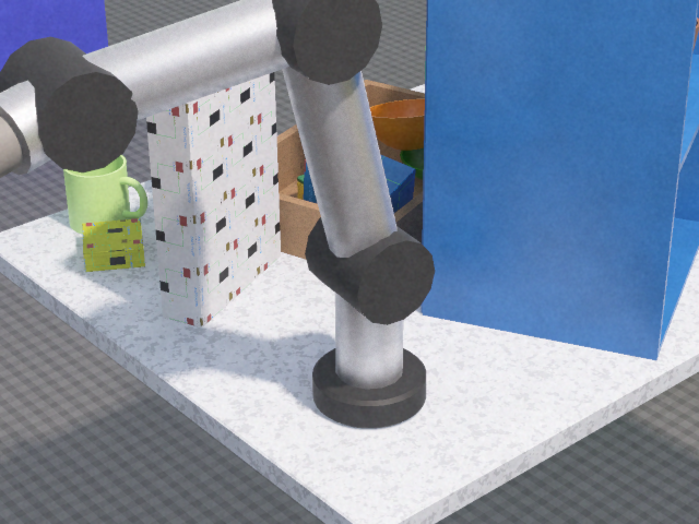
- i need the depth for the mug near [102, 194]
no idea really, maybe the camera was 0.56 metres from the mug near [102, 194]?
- Around 1.89 metres.
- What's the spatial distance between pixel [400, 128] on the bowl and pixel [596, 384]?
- Around 0.53 metres.
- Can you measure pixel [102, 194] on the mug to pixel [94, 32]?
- Around 2.48 metres.
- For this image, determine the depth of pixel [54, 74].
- Around 1.28 metres.
